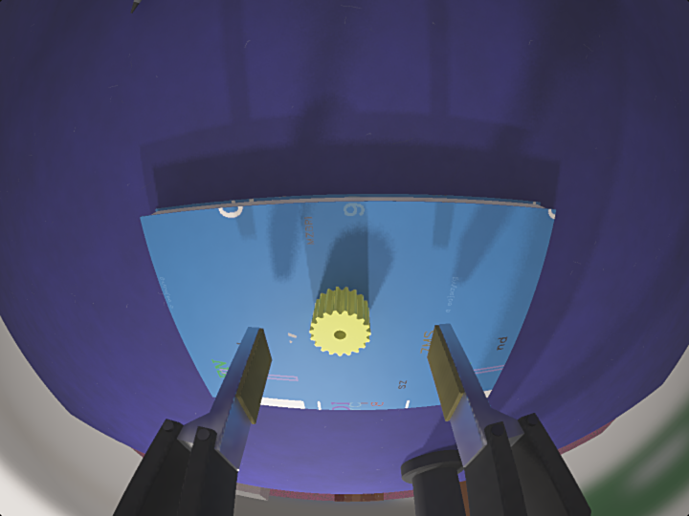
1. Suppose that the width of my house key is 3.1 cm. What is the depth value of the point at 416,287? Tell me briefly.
About 13.5 cm.
